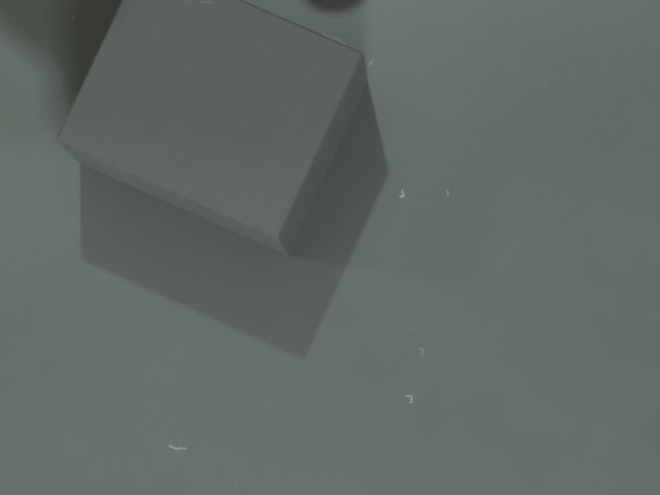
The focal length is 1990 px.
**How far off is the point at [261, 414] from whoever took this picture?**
I'd estimate 834 millimetres.

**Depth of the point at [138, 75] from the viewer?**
Maybe 798 millimetres.

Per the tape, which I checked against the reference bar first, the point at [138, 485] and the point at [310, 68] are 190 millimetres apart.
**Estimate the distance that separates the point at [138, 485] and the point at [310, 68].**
Straight line: 190 millimetres.

